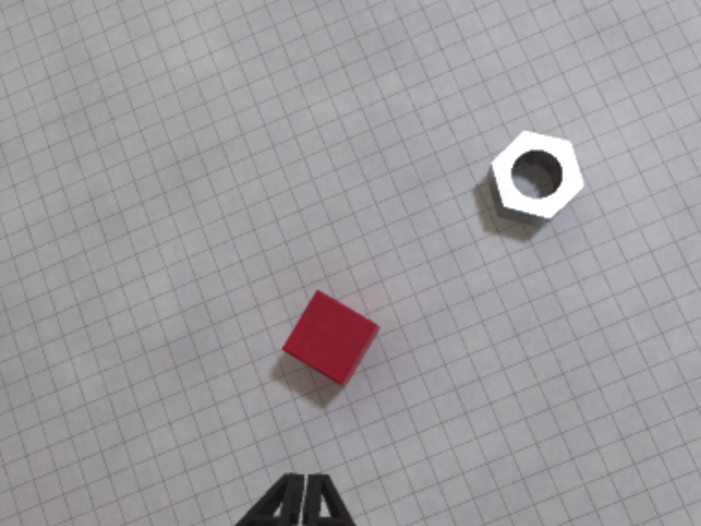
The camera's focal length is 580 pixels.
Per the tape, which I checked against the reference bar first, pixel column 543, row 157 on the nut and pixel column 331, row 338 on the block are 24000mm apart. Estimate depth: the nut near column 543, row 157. about 242mm
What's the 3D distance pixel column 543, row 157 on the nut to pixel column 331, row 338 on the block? That 24000mm doesn't fit this picture. I'd estimate 115mm.
